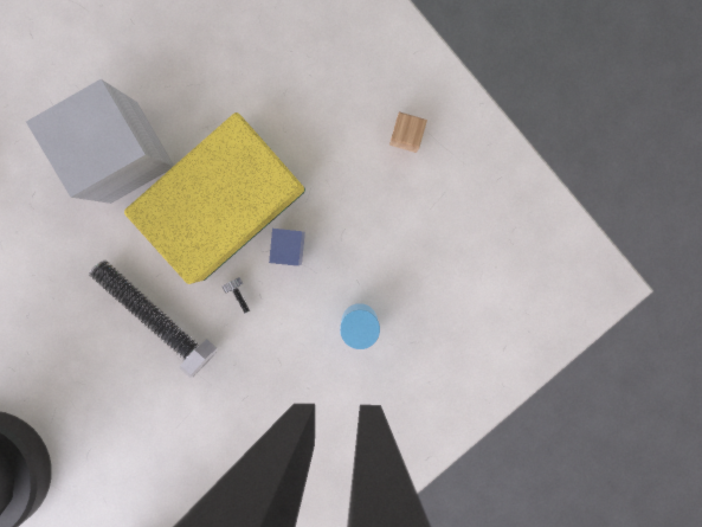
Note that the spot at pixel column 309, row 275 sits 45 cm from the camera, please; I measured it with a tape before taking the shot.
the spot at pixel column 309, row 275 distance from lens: 45 cm
